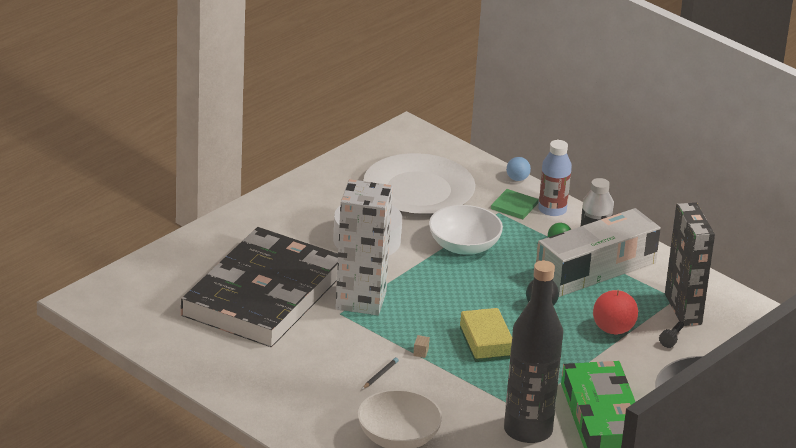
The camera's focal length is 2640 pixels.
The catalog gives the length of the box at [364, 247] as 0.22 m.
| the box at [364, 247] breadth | 0.08 m |
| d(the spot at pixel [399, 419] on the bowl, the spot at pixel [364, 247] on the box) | 0.32 m |
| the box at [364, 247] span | 0.22 m |
